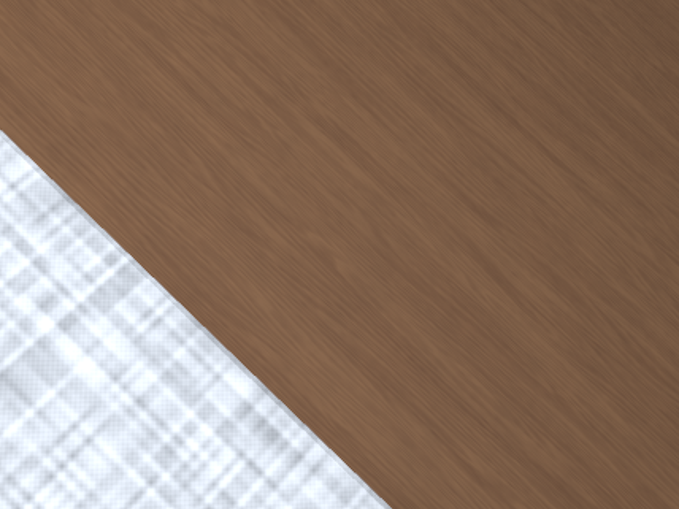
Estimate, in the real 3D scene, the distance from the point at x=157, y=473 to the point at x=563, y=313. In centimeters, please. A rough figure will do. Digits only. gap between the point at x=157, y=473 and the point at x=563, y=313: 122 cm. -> 122
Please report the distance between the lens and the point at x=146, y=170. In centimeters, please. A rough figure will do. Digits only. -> 123
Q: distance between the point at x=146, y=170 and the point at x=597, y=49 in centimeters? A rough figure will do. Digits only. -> 108
